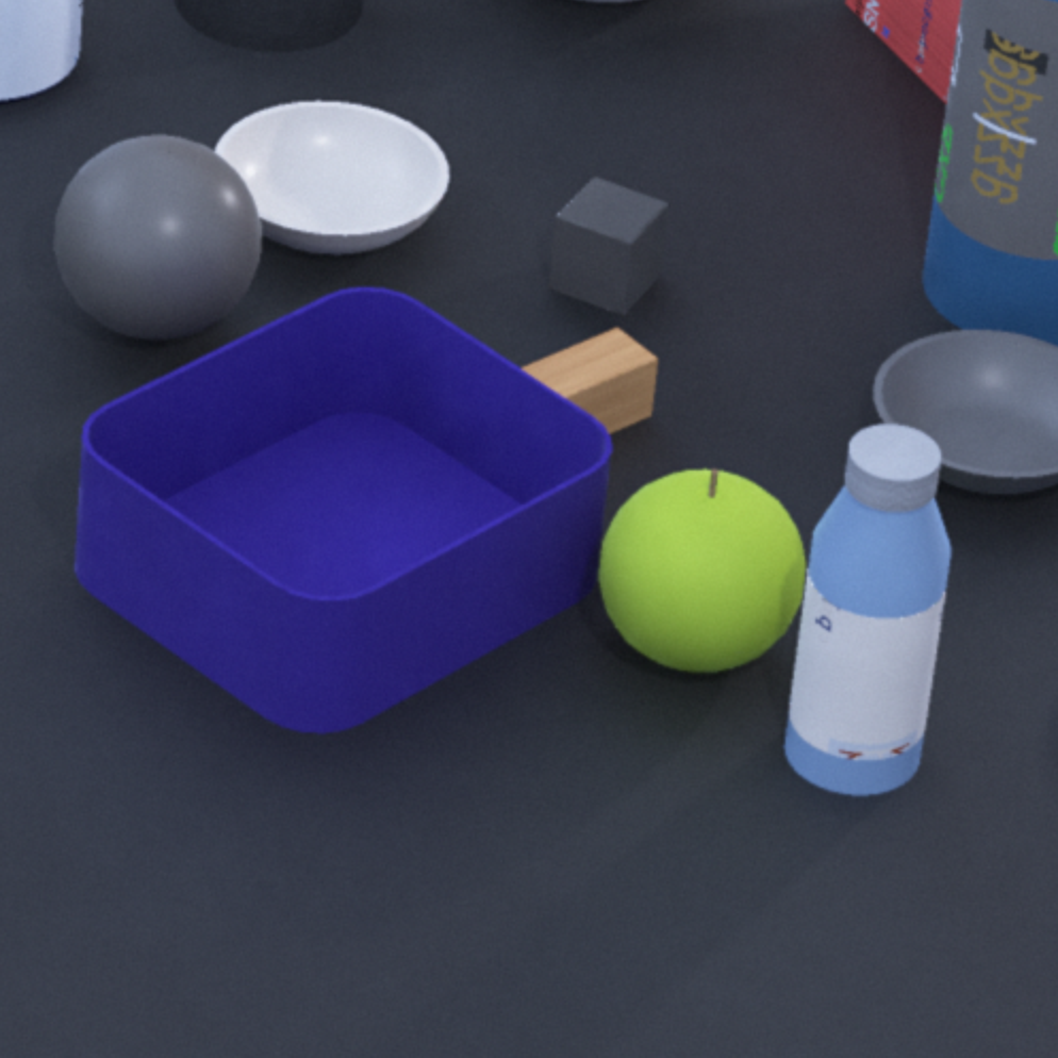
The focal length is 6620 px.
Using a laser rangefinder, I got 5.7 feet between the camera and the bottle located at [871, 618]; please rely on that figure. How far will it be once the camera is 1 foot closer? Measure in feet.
That comes to 4.7 feet.
